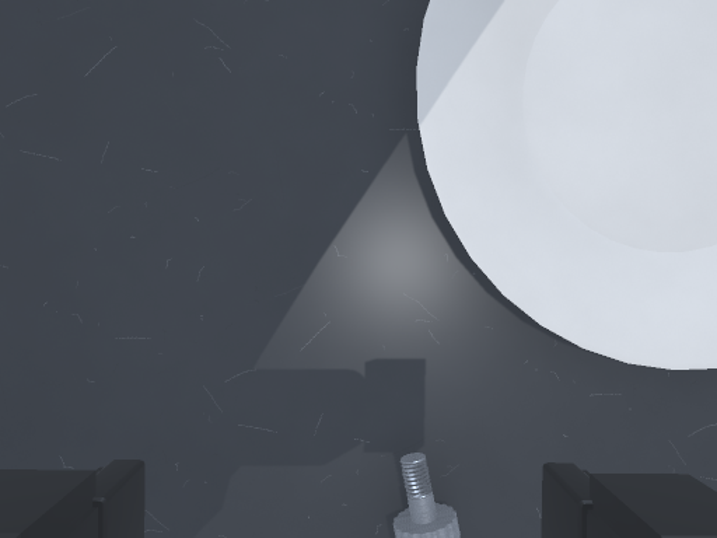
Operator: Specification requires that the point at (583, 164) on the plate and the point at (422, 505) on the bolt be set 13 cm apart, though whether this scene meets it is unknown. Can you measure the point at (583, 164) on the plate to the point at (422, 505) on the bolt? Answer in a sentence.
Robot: The distance from the point at (583, 164) on the plate to the point at (422, 505) on the bolt is 17.2 cm.
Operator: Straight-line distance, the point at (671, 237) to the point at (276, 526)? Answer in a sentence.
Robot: Taking depth into account, the point at (671, 237) and the point at (276, 526) are 23.1 cm apart.
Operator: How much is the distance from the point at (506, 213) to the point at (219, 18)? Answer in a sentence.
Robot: The direct distance between the point at (506, 213) and the point at (219, 18) works out to 15.8 cm.
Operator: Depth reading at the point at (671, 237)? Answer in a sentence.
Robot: The depth of the point at (671, 237) is 27.6 cm.
